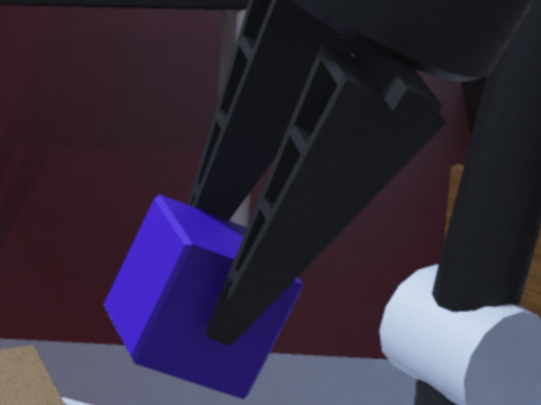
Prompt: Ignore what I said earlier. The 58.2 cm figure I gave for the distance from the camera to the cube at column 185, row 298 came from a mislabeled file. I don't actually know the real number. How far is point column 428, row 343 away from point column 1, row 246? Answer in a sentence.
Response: It's about 186.2 cm.

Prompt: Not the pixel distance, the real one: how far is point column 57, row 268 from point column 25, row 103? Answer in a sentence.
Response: They're about 69.5 cm apart.

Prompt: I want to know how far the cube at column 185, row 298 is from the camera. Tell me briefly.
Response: Estimated at 44.4 cm.

